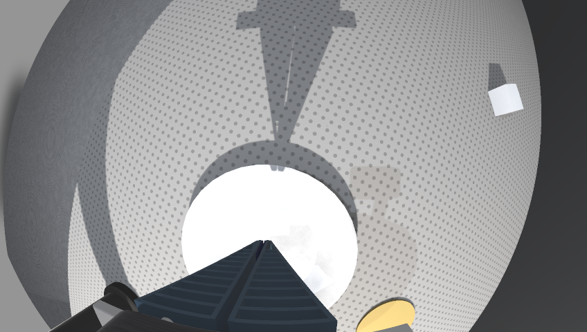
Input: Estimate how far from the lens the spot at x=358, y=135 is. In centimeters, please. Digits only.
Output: 23.5
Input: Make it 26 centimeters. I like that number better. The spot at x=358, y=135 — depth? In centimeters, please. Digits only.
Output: 23.5
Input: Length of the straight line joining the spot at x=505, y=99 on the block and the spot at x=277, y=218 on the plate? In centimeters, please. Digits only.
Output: 40.1
